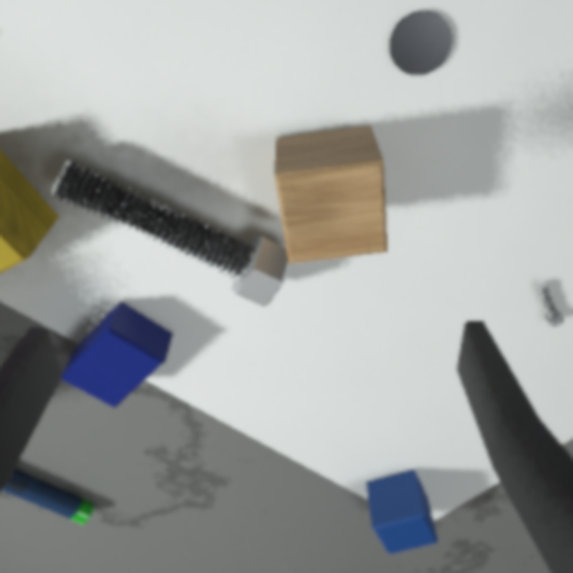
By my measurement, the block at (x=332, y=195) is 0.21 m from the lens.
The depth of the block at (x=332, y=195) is 0.21 m.
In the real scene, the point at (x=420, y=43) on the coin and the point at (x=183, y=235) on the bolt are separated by 0.13 m, point to point.
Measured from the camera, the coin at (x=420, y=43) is 0.213 m away.
